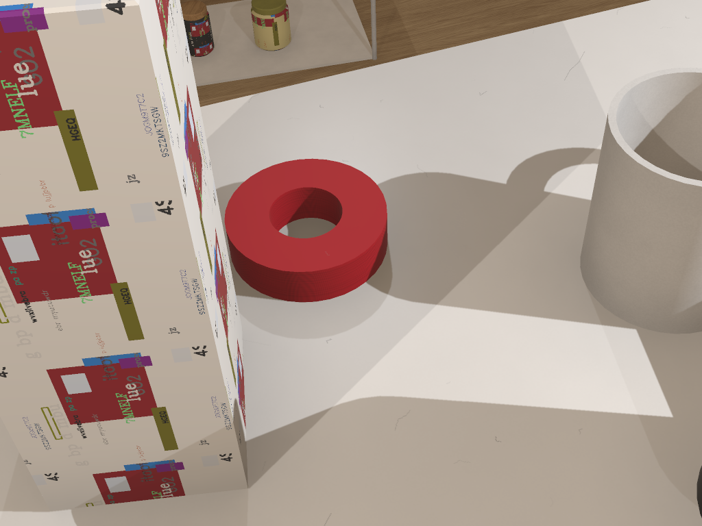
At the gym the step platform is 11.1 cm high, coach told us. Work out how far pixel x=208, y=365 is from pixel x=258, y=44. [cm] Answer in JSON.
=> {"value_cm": 191.2}
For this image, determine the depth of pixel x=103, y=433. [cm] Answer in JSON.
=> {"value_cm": 32}
